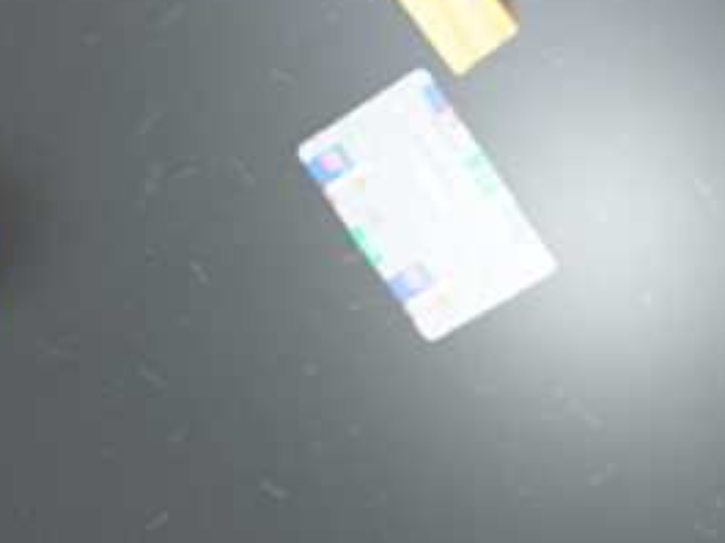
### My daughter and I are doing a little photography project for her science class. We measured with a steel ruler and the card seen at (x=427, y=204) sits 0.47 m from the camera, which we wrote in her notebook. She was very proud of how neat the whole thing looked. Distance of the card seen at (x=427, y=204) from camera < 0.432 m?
No

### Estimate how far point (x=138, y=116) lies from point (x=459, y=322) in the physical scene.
I get 0.154 m.

